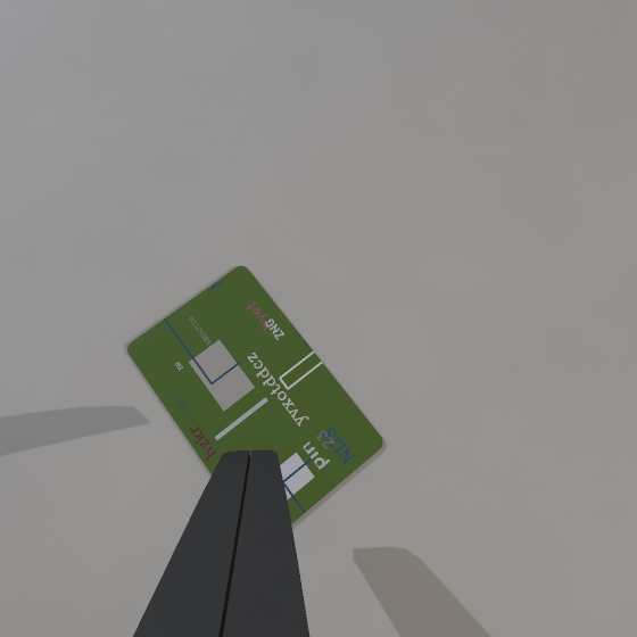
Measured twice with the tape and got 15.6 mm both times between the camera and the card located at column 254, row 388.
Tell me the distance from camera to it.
That 15.6 mm doesn't fit this picture. I'd estimate 15.6 cm.
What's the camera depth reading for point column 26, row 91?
18.8 cm
